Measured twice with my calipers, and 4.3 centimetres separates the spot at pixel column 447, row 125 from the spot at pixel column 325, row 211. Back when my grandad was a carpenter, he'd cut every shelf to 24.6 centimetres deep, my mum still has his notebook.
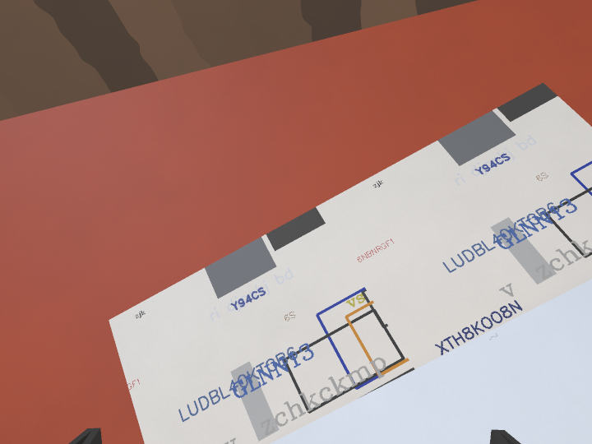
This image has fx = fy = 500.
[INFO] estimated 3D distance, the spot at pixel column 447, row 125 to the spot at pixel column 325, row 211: 4.3 centimetres
